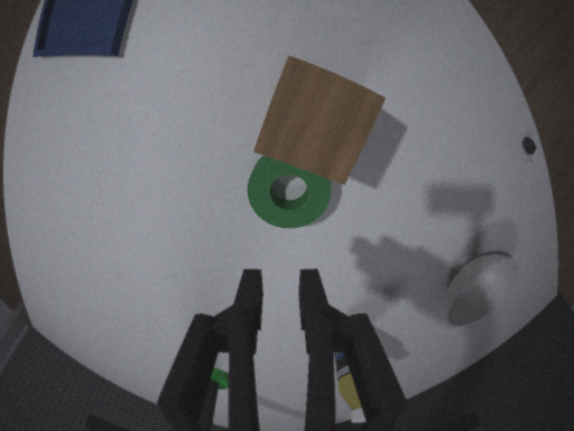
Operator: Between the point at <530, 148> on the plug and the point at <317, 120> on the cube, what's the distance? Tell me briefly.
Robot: Approximately 26.2 cm.
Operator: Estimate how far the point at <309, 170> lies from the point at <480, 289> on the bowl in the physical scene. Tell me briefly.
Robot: roughly 34.3 cm
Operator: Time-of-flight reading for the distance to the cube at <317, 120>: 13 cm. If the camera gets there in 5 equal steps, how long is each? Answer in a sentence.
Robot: That would be 2.6 cm.
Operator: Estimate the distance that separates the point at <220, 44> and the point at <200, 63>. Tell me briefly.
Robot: Straight line: 2.2 cm.
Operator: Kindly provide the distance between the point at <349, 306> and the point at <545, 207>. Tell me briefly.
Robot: Straight line: 33.4 cm.
